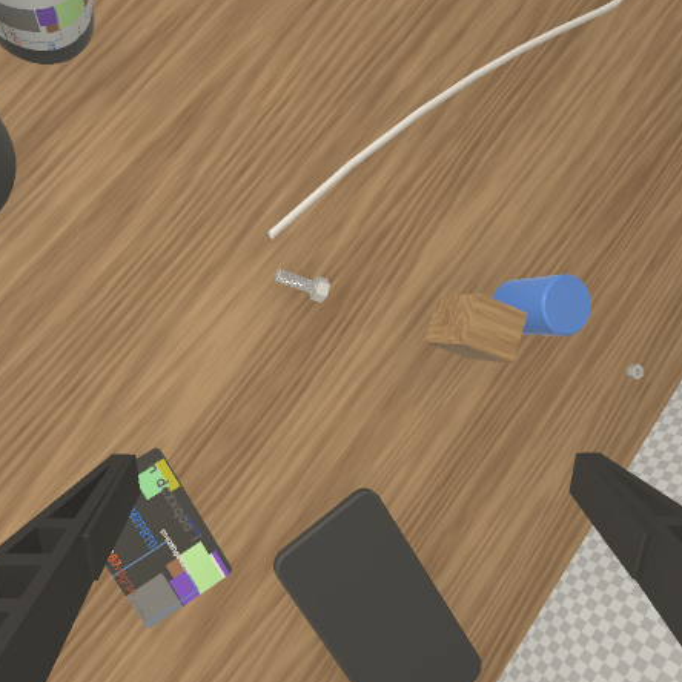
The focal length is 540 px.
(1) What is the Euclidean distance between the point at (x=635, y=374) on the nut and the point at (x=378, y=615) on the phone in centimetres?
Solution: 25.7cm
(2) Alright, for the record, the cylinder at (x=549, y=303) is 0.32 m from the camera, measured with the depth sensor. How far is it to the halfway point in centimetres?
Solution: 16cm
